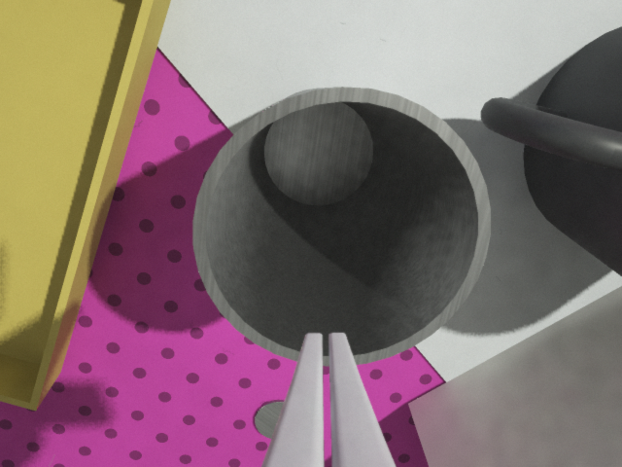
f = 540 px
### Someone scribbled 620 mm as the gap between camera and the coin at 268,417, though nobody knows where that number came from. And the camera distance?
About 259 mm

